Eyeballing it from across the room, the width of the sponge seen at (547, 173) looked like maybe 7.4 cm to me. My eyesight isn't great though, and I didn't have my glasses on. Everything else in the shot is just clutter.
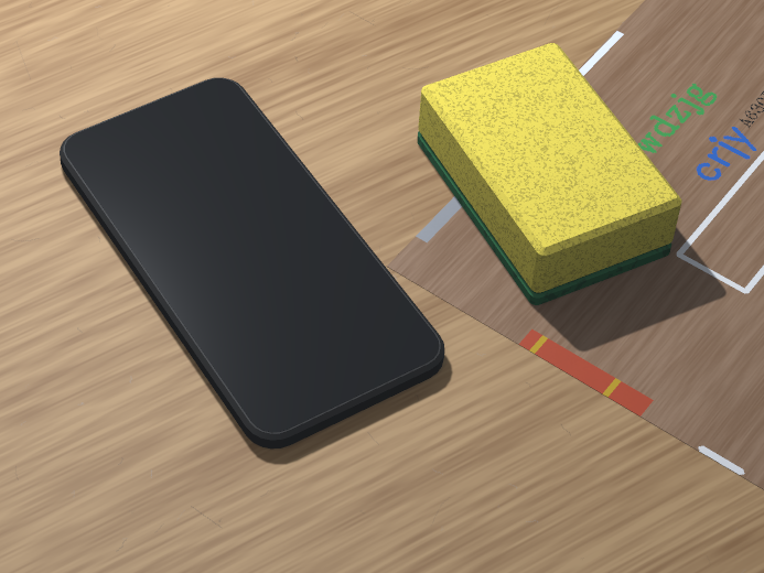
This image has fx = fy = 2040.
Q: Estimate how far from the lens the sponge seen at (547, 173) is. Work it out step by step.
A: Real span ~ 6.3 cm
Edge pixels: (473, 221), (618, 120)
Span in the image = sqrt((618 - 473)**2 + (221 - 120)**2) = 177 px
Distance = focal length * real span / span in the image = 2040 * 6.3 / 177 = 72.6 cm
